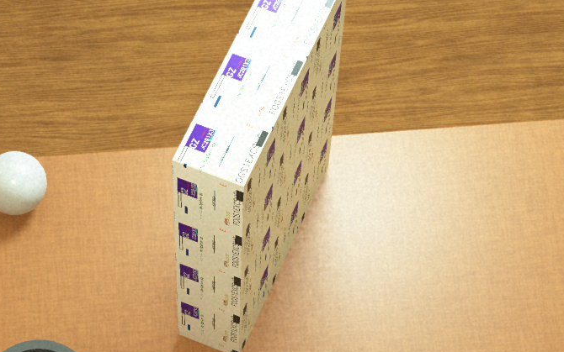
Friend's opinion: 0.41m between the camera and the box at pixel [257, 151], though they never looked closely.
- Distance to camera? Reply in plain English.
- The distance between the lens and the box at pixel [257, 151] is 1.33m.
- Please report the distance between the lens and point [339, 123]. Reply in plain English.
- The distance from the camera to point [339, 123] is 2.73m.
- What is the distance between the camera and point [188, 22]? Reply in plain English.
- Relative to the camera, point [188, 22] sits at a depth of 2.82m.
